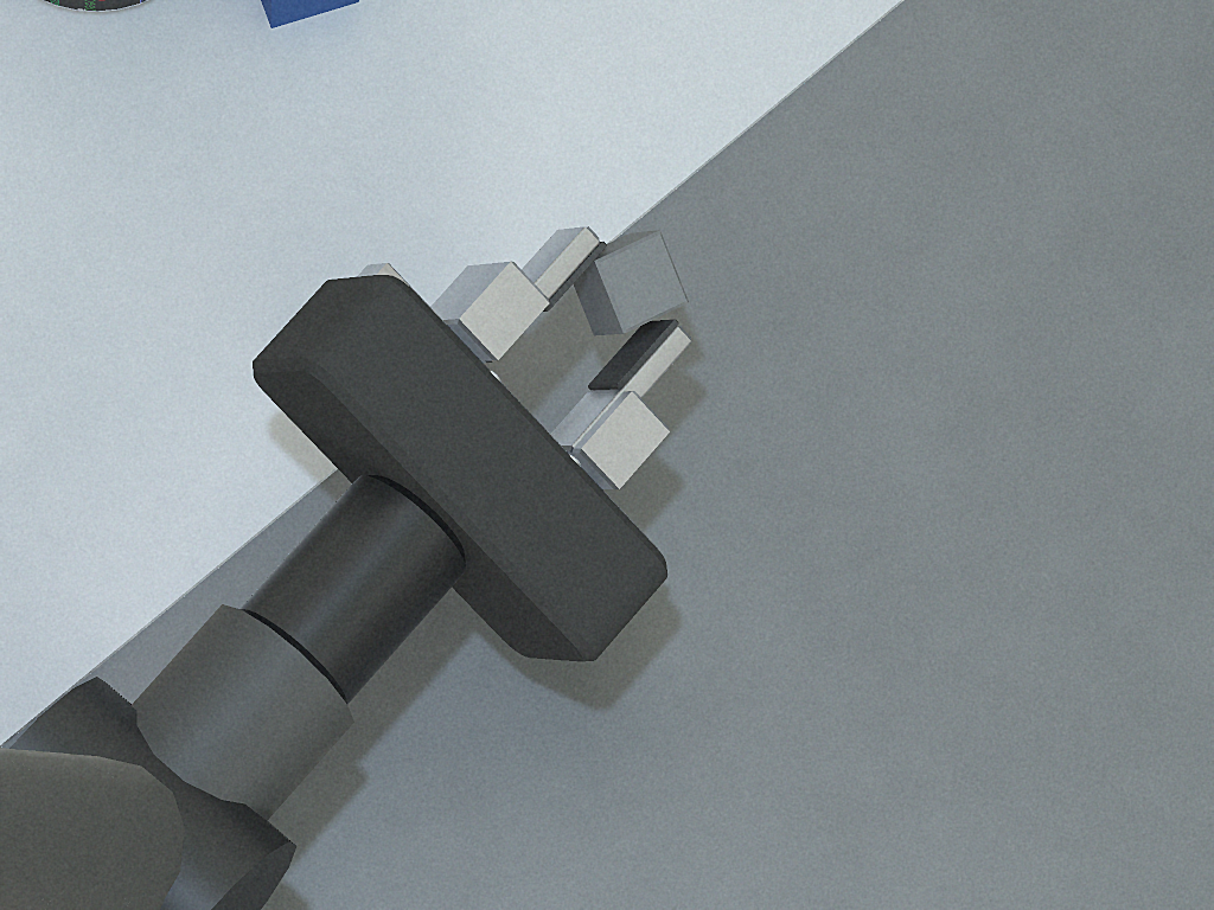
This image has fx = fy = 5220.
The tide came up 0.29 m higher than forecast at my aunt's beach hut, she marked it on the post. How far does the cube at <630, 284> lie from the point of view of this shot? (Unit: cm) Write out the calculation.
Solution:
Real size ≈ 2.9 cm
Edge pixels: (581, 301), (674, 264)
Size in the image = √((674 − 581)² + (301 − 264)²) = 100 px
Distance from the camera = focal length × real size ÷ size in the image = 5220 × 2.9 ÷ 100 = 151.4 cm
